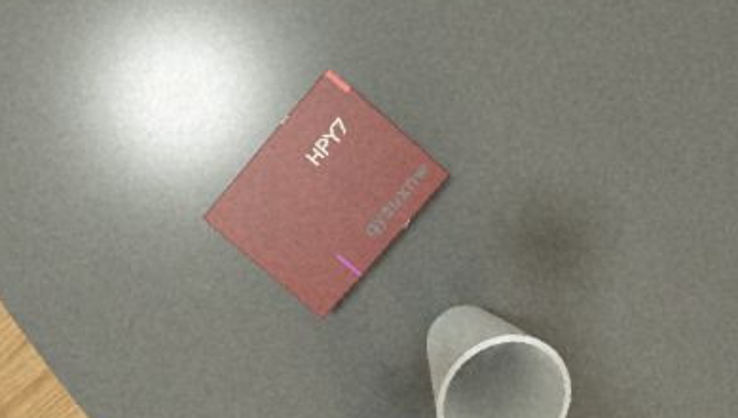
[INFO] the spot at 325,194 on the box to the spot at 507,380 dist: 0.152 m
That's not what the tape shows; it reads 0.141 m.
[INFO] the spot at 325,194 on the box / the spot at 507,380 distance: 0.141 m
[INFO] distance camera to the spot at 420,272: 0.35 m
